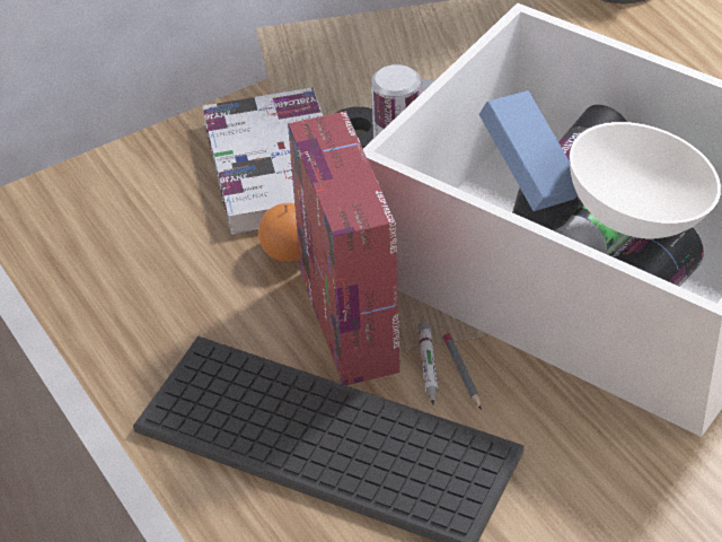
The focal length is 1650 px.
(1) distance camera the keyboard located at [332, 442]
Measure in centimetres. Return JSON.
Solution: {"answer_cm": 158}
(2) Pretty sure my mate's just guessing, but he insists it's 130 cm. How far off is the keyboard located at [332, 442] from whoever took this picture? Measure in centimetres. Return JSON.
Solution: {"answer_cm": 158}
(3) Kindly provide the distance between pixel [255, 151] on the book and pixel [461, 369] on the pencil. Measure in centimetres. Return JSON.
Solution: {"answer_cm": 39}
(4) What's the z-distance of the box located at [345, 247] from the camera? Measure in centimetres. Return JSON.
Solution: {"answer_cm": 152}
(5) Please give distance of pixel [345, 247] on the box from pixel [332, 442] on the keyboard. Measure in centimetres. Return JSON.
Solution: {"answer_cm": 20}
